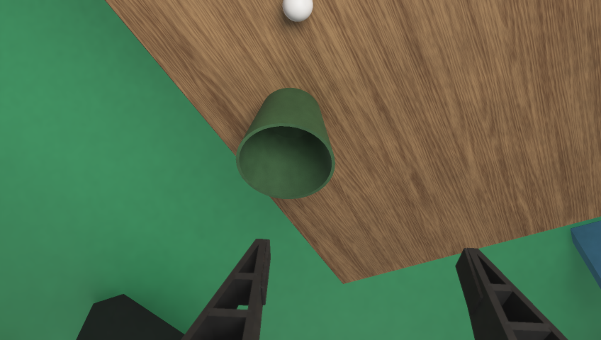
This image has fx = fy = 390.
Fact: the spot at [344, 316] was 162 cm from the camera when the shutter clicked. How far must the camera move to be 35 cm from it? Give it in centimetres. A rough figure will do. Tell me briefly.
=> That would be 127 cm.
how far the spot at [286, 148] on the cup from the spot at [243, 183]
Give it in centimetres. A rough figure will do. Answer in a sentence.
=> The Euclidean distance from the spot at [286, 148] on the cup to the spot at [243, 183] measures 82 cm.
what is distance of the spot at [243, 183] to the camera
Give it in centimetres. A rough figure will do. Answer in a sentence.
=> Measured from the camera, the spot at [243, 183] is 114 cm away.
